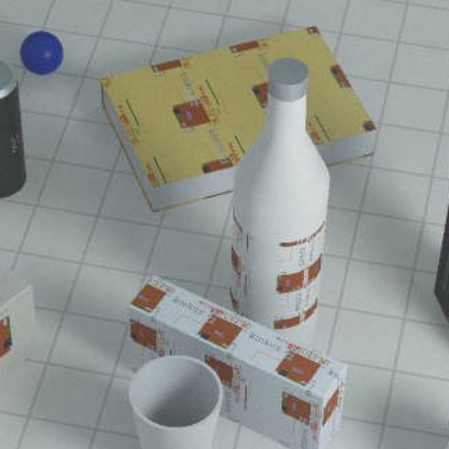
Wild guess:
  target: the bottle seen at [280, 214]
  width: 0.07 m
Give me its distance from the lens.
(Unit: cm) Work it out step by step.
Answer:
Real size ≈ 7.4 cm
Edges: (233, 198), (326, 203)
Size in pixels = √((326 - 233)² + (203 - 198)²) = 93 px
Focal length ≈ 1870 px
Depth = focal length × real size / size in pixels = 1870 × 7.4 / 93 = 148.8 cm
